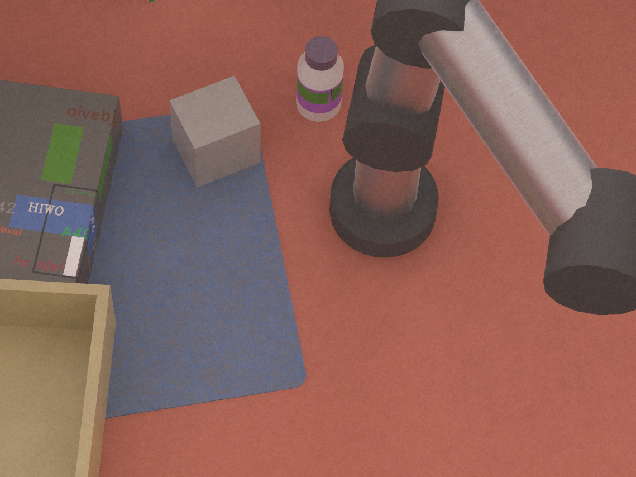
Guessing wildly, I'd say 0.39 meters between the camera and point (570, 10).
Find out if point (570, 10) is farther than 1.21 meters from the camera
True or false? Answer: True.
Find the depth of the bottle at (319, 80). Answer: The camera is separated from the bottle at (319, 80) by 1.7 meters.
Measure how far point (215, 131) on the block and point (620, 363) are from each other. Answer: Taking depth into account, point (215, 131) on the block and point (620, 363) are 0.42 meters apart.
